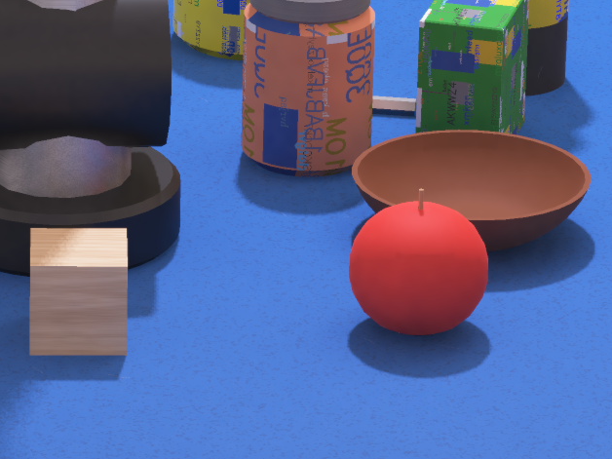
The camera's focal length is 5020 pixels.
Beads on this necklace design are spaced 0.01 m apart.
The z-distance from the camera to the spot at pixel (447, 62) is 2.66 m.
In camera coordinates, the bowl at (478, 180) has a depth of 2.64 m.
